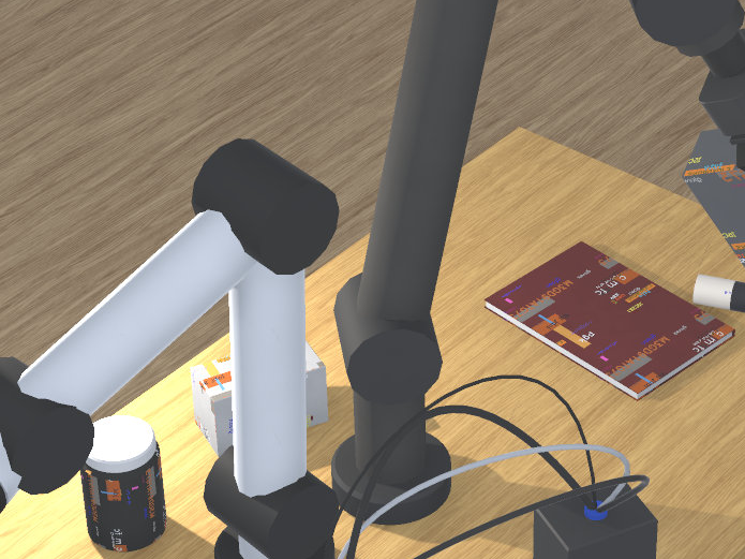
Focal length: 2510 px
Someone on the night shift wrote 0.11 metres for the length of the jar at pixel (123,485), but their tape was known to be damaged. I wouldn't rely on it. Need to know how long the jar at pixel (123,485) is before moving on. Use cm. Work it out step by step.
Depth: about 242.5 cm
Edges: (115, 415), (129, 551)
Size in the image = sqrt((129 - 115)^2 + (551 - 415)^2) = 137 px
Physical size = depth * size in the image / focal length = 242.5 * 137 / 2510 = 13.2 cm
